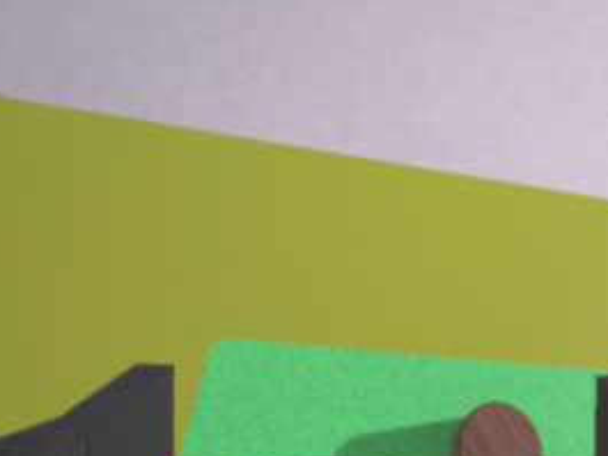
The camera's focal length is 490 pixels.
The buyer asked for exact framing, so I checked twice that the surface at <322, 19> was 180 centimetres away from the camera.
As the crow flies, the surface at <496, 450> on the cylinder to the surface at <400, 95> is 148.2 centimetres.
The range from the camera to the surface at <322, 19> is 180 centimetres.
